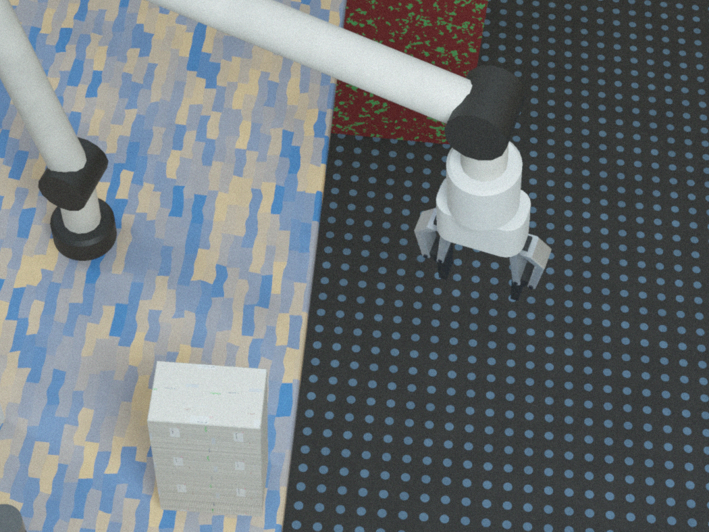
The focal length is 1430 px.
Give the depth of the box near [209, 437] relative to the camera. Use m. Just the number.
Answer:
1.27
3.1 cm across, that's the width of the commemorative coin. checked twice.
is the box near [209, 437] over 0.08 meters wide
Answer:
Yes
